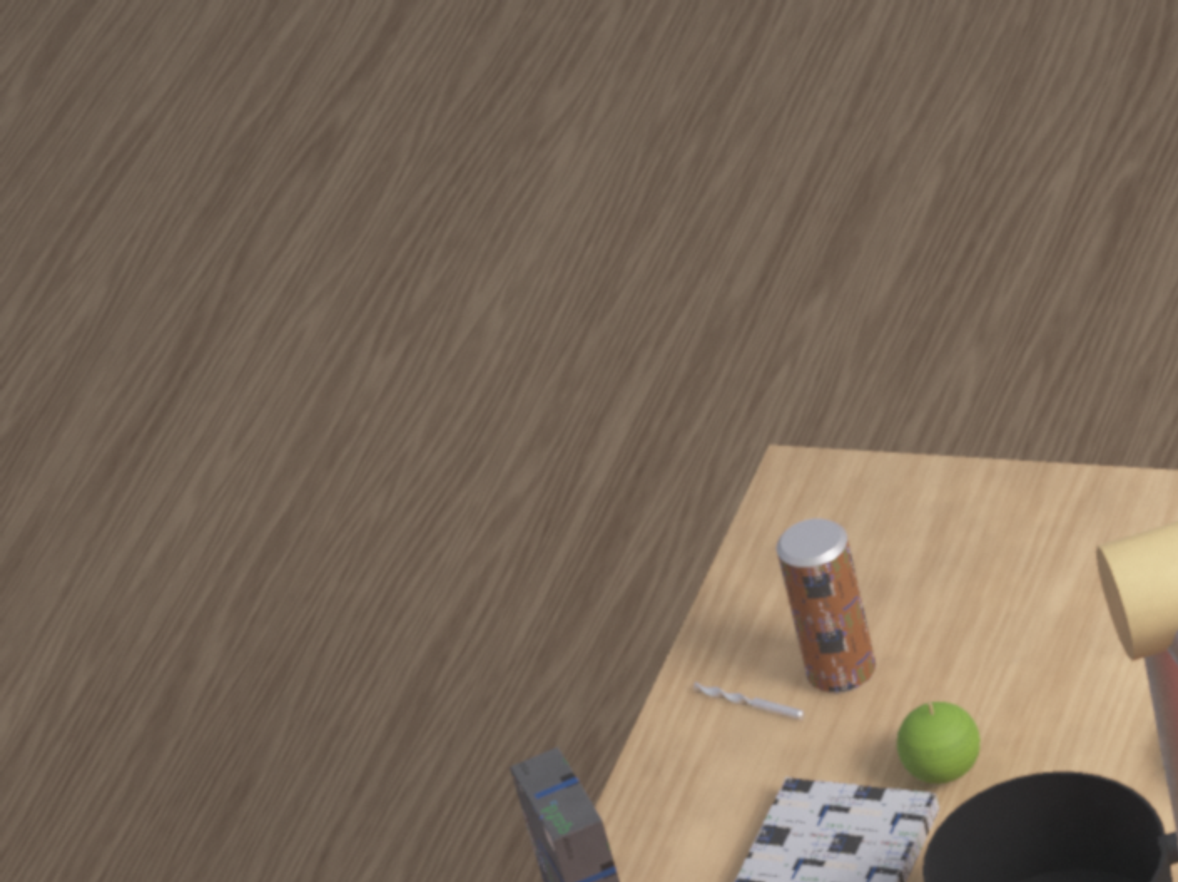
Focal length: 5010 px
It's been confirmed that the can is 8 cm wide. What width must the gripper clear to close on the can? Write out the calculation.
Real size ≈ 8.0 cm, as given
So the width is 8.0 cm.
